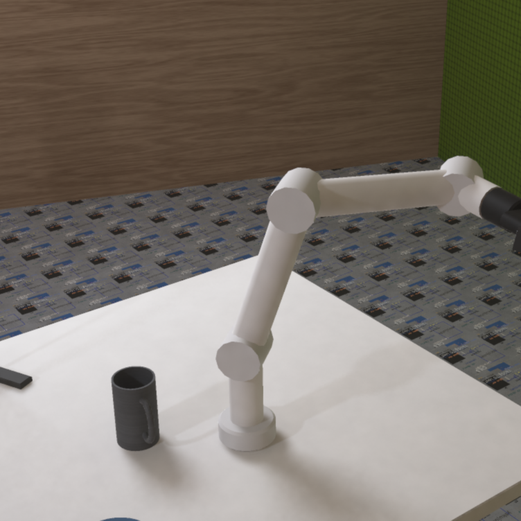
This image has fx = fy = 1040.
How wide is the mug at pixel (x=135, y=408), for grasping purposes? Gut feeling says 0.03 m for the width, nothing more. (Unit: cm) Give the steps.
Depth: about 158.5 cm
Edges: (113, 410), (156, 406)
Span in the image = sqrt((156 - 113)^2 + (410 - 406)^2) = 43 px
True span = depth * span in the image / focal length = 158.5 * 43 / 1040 = 6.6 cm
